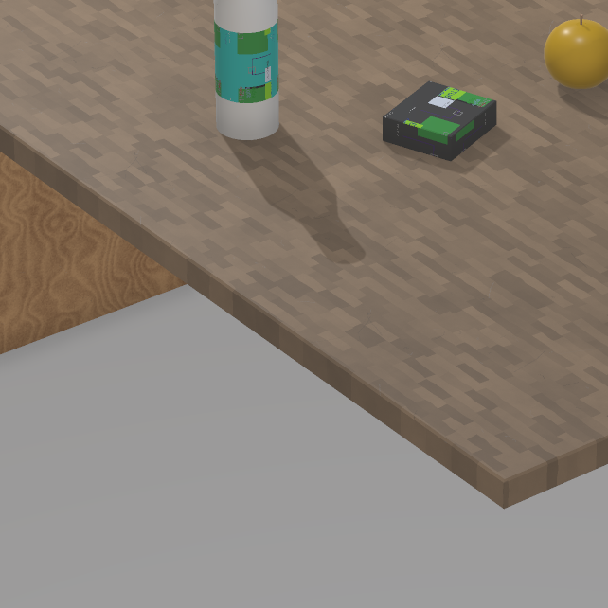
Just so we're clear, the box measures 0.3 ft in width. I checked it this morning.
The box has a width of 0.3 ft.
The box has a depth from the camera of 14.7 ft.
